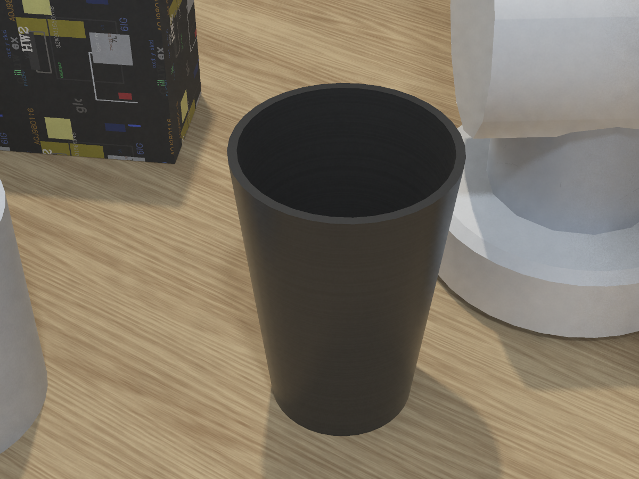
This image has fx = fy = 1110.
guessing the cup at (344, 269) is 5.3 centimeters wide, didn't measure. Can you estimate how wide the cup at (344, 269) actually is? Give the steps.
Depth ~ 35.2 cm
Opposite edges: (242, 233), (436, 280)
Span in pixels = sqrt((436 - 242)**2 + (280 - 233)**2) = 200 px
True span = depth * span in pixels / focal length = 35.2 * 200 / 1110 = 6.3 cm
